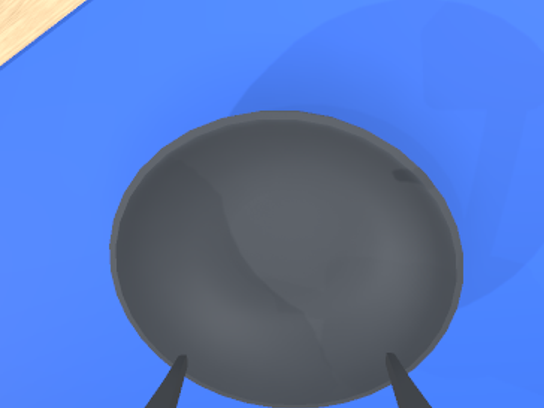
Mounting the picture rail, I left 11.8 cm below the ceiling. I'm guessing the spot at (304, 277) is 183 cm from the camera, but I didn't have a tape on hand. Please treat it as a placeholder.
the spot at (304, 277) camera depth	25.4 cm.
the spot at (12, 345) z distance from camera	30.6 cm.
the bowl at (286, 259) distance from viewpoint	25 cm.
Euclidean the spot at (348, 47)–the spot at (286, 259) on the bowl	10.9 cm.
